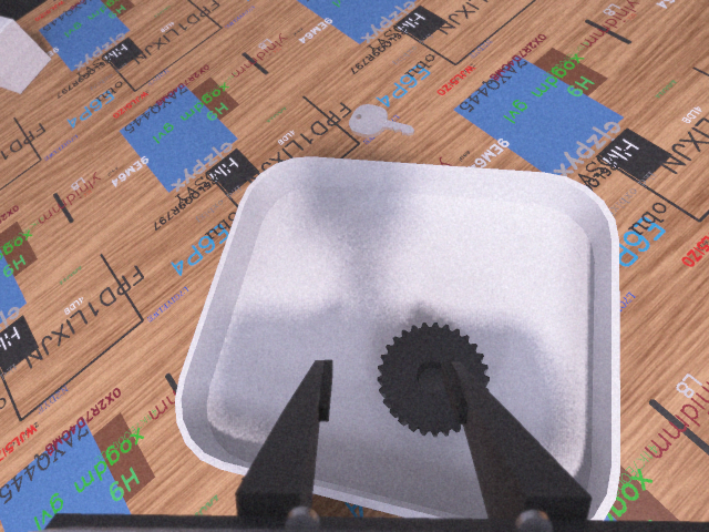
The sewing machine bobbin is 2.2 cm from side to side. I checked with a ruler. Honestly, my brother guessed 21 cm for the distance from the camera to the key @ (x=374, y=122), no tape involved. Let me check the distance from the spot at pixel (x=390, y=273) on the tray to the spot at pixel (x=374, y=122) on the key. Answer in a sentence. I'd say 10.4 cm.
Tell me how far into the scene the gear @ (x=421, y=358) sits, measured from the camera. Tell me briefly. Approximately 20.2 cm.
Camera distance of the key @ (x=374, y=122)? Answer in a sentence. It's about 28.3 cm away.
